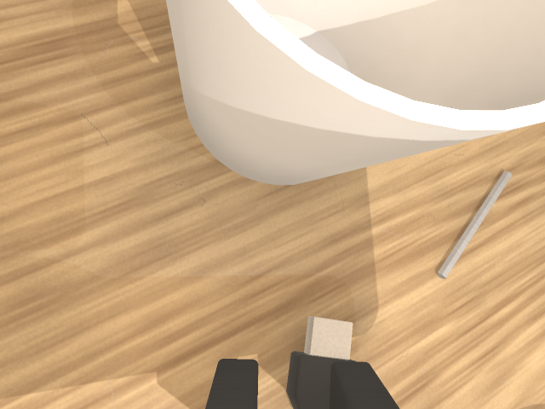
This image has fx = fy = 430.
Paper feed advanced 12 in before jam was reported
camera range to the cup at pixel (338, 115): 2.5 in.
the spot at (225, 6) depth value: 2.2 in.
